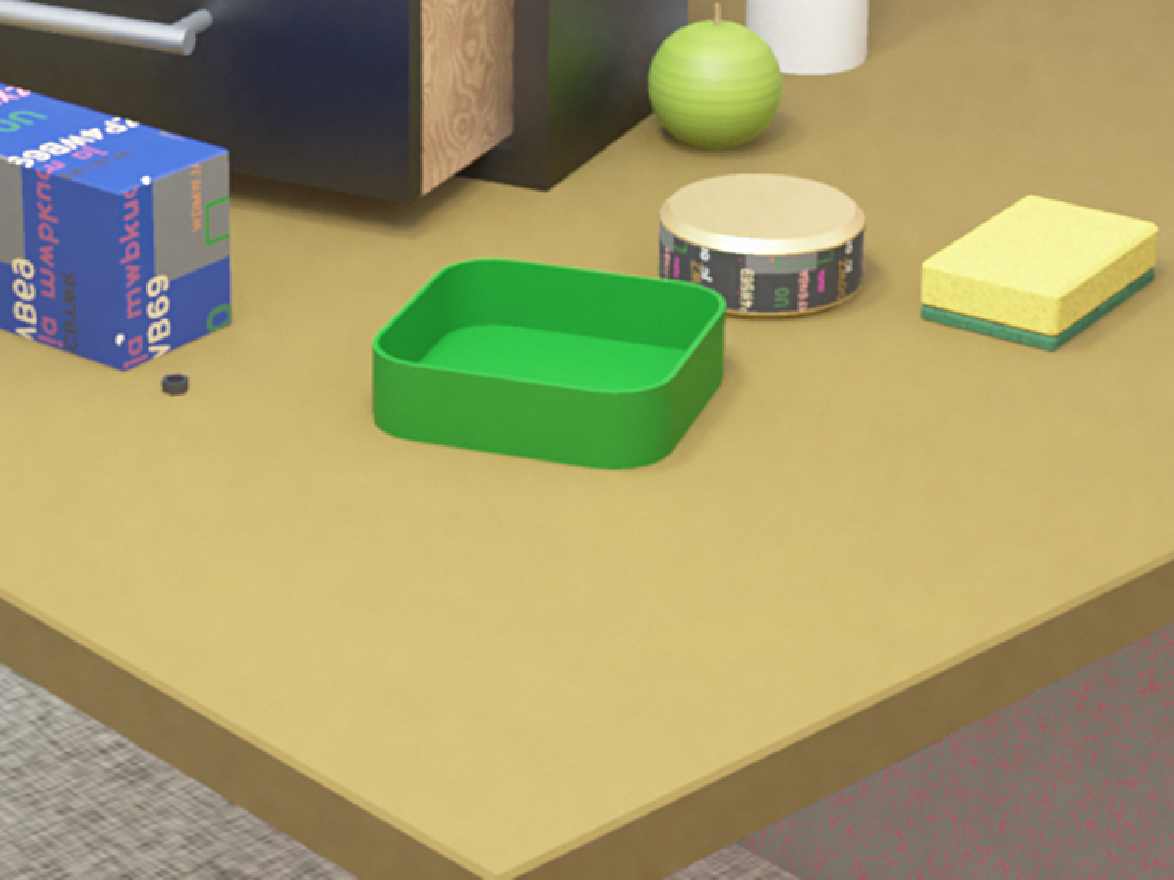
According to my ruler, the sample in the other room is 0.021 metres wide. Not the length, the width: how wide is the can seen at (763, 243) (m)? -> 0.08 metres.
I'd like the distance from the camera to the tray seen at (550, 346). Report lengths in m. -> 1.46 metres.
